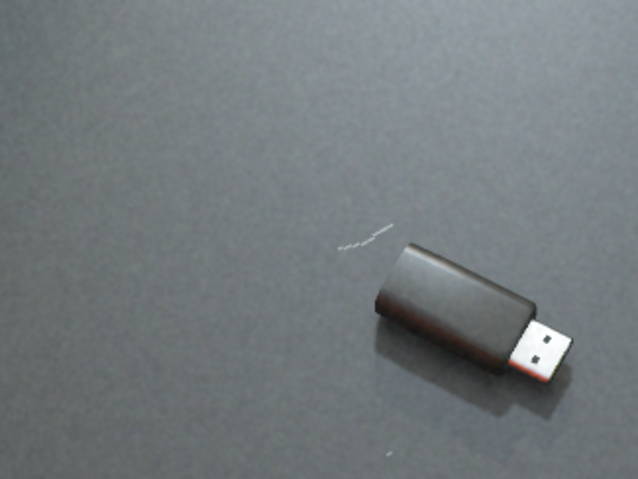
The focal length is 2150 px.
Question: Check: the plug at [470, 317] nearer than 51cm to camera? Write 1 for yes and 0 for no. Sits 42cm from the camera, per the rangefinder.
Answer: 1

